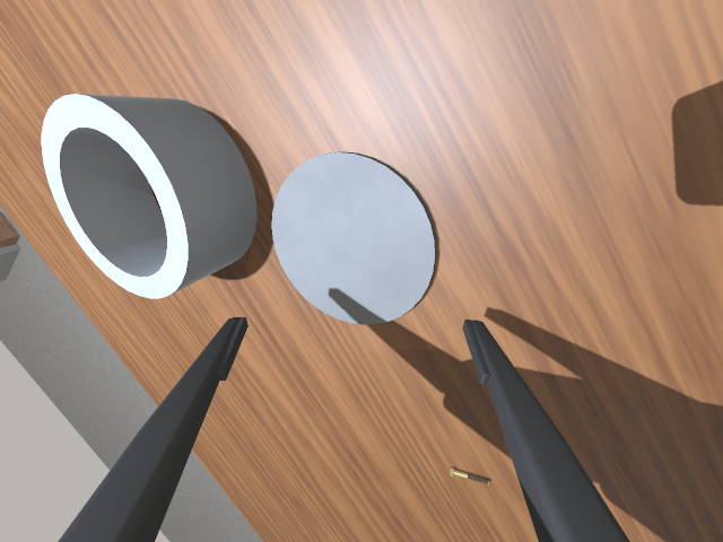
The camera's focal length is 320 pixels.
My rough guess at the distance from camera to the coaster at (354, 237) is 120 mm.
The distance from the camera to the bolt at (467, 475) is 201 mm.
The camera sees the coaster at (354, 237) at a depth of 165 mm.
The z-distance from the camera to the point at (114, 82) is 195 mm.
